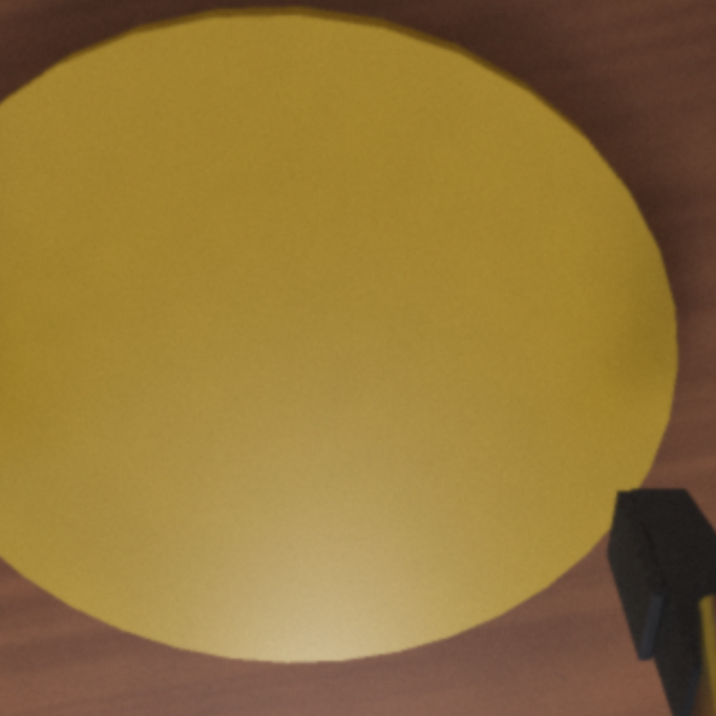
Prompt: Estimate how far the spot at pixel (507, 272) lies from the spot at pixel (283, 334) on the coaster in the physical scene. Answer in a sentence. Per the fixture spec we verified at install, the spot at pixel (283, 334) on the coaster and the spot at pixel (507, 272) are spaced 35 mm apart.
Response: It's 35 mm, as stated.

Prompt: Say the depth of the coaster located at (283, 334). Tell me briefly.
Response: 136 mm from the camera.

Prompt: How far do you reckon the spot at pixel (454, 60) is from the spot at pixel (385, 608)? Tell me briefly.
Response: 103 mm

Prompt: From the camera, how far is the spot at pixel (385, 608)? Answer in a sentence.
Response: The camera is 170 mm from the spot at pixel (385, 608).

